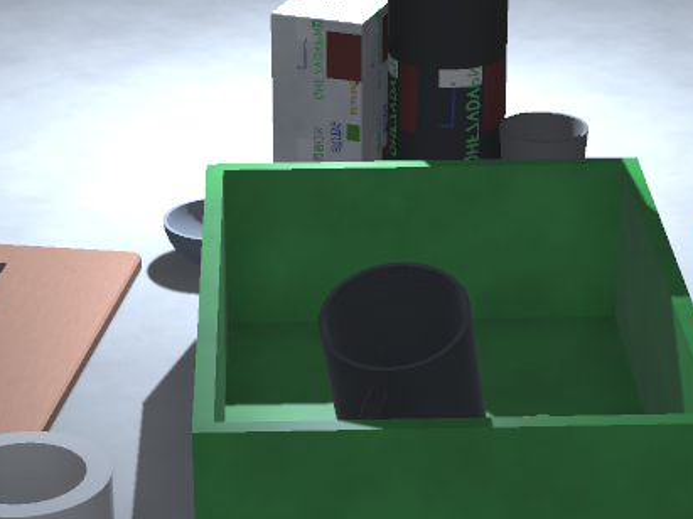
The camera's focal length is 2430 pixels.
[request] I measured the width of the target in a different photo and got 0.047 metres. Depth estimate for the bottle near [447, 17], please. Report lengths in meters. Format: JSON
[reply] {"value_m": 1.75}
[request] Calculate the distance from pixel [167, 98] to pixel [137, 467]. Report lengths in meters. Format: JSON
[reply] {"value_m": 0.68}
